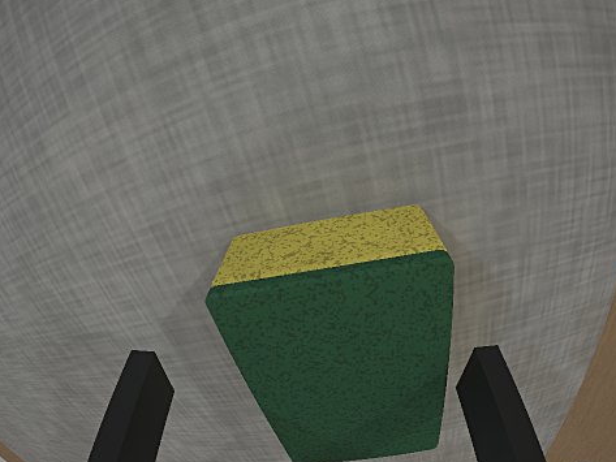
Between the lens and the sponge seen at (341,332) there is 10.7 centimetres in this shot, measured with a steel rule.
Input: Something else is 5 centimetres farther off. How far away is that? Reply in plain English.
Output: That would be 15.7 centimetres.
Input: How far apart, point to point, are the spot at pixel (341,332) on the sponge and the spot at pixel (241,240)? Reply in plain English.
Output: The straight-line distance between the spot at pixel (341,332) on the sponge and the spot at pixel (241,240) is 5.3 centimetres.
